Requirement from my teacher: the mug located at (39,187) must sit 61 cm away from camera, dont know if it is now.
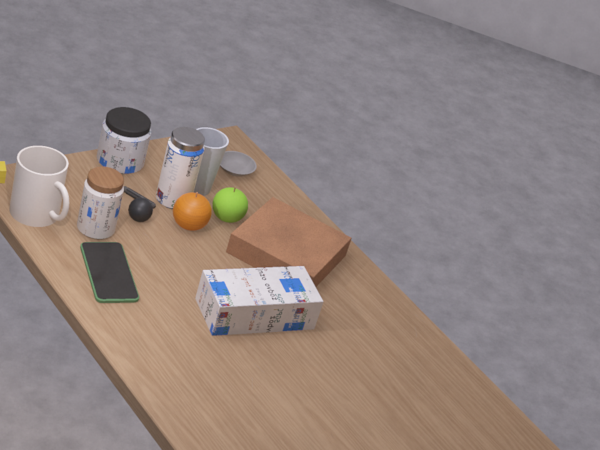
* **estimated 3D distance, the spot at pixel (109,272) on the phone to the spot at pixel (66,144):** 158 cm
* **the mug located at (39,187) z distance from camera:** 212 cm
